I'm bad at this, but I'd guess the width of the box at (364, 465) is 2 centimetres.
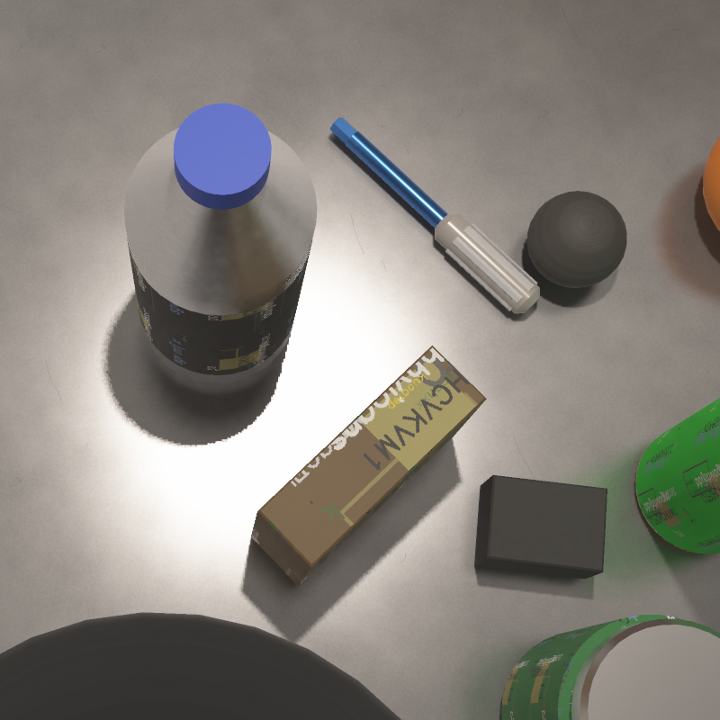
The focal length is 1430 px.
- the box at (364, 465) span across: 3 centimetres
